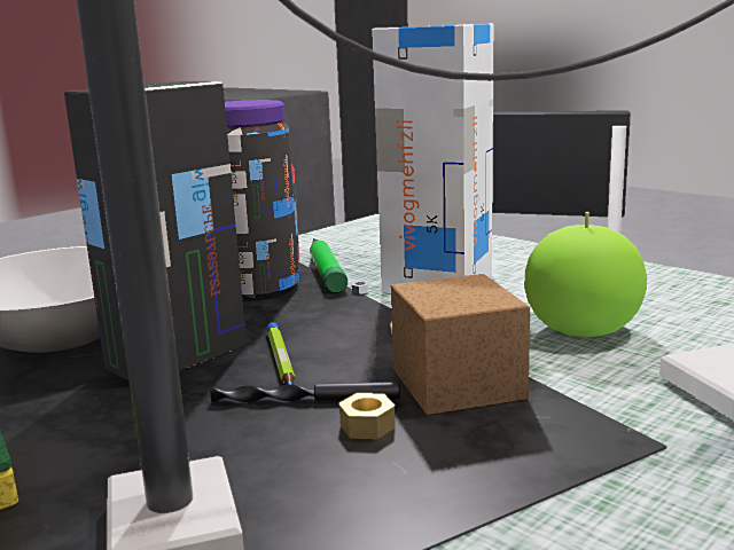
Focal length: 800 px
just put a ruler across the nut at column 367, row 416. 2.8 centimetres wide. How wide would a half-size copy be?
1.4 centimetres
